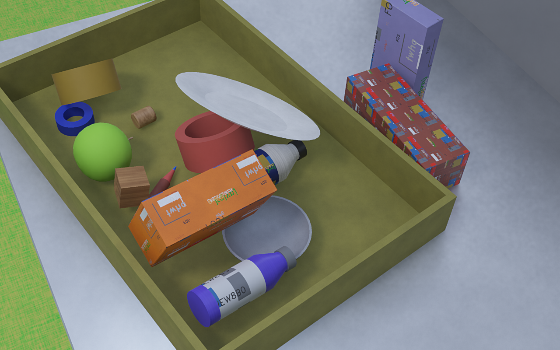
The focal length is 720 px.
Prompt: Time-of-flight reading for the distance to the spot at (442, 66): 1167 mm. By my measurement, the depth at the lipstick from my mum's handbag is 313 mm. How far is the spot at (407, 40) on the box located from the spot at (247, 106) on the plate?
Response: 244 mm

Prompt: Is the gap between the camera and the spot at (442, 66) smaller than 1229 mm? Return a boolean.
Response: true

